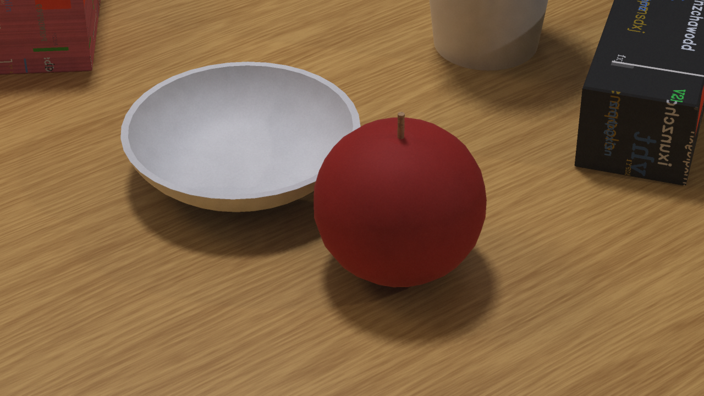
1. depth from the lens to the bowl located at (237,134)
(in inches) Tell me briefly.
Roughly 25.9 inches.
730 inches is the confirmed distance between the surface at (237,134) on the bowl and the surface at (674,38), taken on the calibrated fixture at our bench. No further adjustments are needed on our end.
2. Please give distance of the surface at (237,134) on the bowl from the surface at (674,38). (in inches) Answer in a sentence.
That 730 inches doesn't fit this picture. I'd estimate 7.4 inches.
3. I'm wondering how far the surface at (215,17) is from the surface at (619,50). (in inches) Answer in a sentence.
My estimate is 8 inches.
